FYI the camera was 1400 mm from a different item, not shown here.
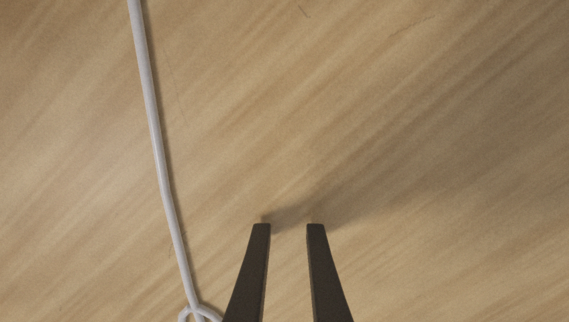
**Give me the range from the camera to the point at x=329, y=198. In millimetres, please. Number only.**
97

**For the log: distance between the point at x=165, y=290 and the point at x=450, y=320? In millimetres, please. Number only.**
120

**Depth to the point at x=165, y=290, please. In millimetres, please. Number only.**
108

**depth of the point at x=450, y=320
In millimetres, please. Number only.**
117

